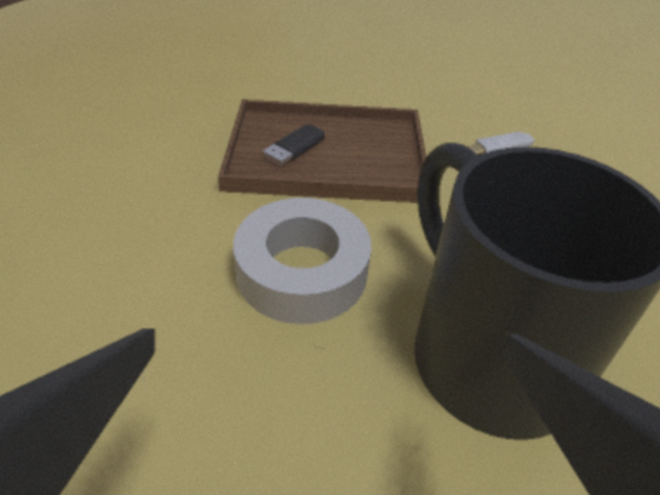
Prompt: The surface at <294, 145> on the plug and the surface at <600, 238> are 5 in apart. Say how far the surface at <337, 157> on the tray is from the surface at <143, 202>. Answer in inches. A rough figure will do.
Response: 3 in

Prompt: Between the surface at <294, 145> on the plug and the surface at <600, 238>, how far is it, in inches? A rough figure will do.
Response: 5 in

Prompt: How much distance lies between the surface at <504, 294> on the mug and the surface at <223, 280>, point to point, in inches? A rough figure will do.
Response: 4 in

